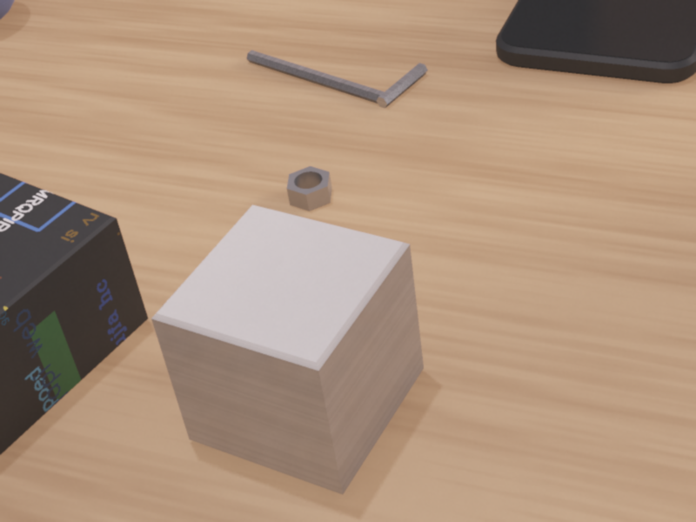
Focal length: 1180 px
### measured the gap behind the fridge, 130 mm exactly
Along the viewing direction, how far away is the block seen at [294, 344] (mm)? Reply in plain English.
About 258 mm from the camera.

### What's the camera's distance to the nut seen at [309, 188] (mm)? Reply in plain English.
Somewhere near 375 mm.

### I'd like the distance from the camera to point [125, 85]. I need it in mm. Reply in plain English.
It's 437 mm away.

